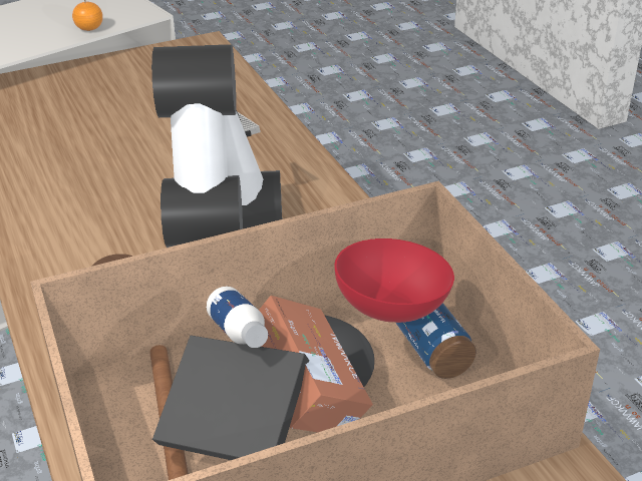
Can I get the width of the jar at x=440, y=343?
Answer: 6.9 cm
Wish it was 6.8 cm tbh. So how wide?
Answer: 6.9 cm
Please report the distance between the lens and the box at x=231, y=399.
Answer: 115.5 cm
